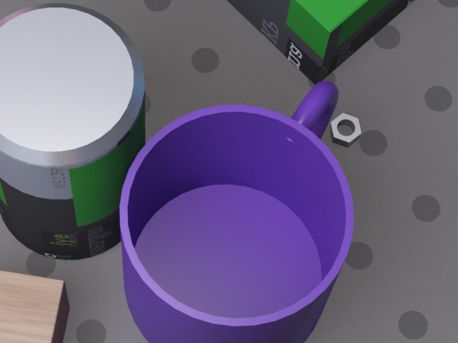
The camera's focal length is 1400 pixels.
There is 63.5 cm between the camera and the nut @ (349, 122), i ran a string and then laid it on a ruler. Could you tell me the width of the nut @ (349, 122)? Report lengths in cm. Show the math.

Depth ≈ 63.5 cm (as stated)
Edge pixels: (330, 125), (360, 135)
Span in the image = √((360 − 330)² + (135 − 125)²) = 32 px
Physical span = depth × span in the image ÷ focal length = 63.5 × 32 ÷ 1400 = 1.5 cm
